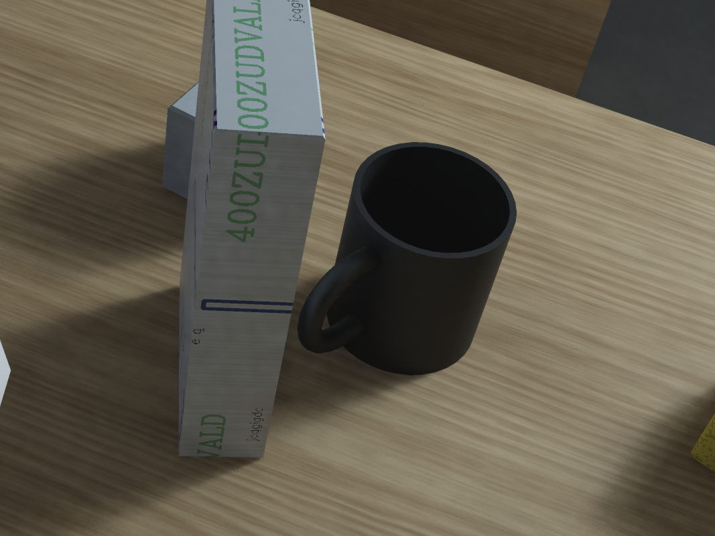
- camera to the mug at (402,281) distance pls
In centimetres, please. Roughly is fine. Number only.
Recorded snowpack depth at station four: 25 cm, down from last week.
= 51
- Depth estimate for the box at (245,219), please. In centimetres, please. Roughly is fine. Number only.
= 40
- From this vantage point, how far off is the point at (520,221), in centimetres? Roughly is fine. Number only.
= 63
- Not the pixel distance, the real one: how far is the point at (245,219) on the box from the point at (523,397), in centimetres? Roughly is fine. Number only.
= 20
